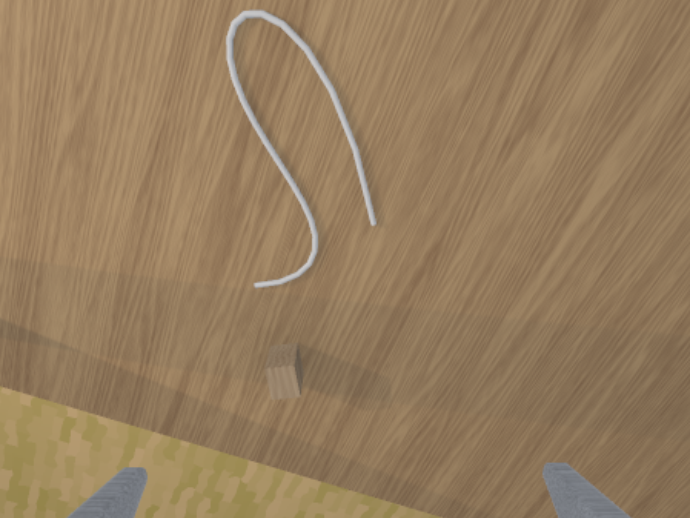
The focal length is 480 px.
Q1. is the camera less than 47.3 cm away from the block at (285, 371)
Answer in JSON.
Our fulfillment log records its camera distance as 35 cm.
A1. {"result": true}

